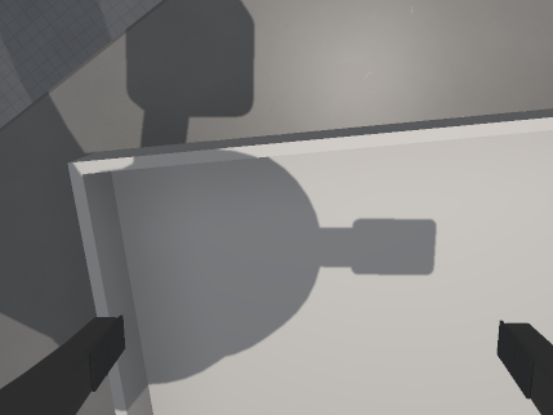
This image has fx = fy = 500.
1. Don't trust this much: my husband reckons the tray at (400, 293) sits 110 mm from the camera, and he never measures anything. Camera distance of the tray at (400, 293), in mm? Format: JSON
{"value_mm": 266}
